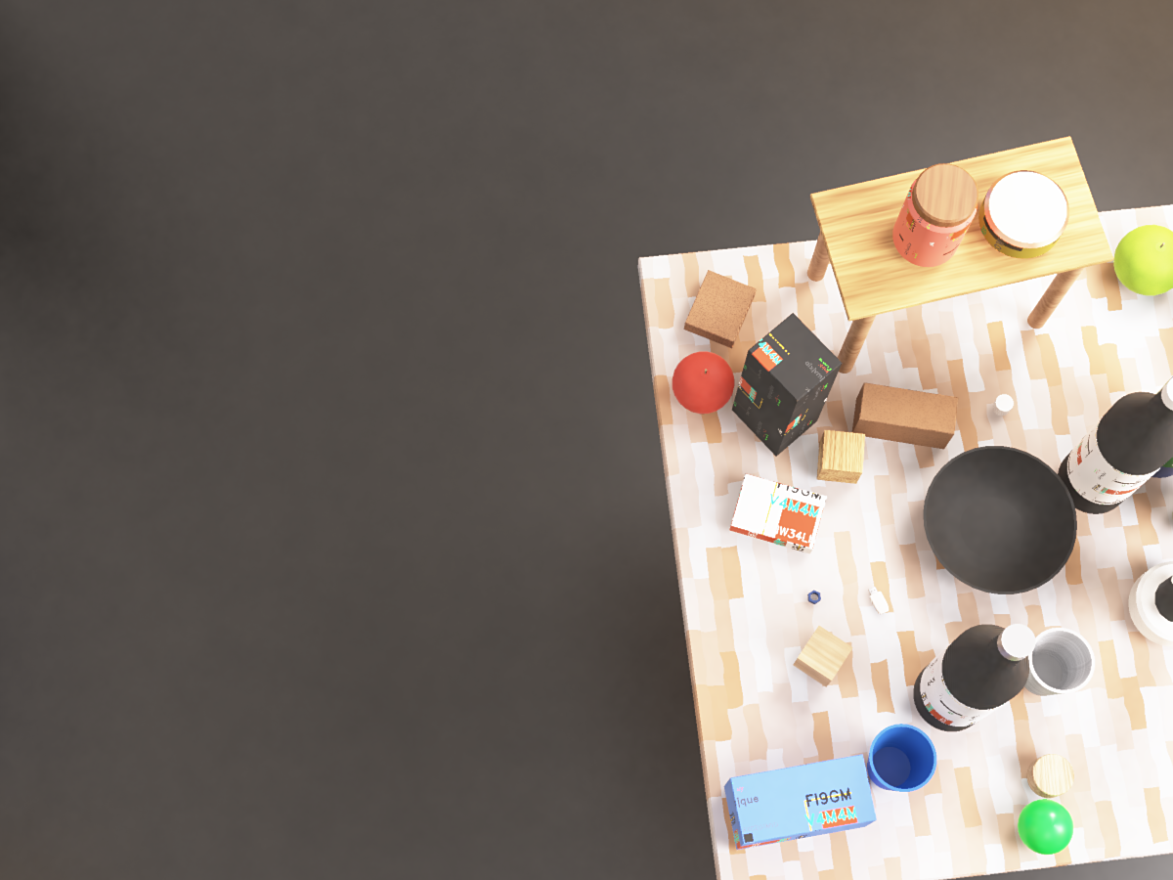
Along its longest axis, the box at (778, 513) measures 0.3 feet.
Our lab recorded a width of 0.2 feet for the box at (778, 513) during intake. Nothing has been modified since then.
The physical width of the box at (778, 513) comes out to 0.2 feet.
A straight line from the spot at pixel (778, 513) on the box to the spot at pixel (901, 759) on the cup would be 0.9 feet long.
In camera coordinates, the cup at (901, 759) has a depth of 5.8 feet.
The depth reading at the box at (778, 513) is 6 feet.
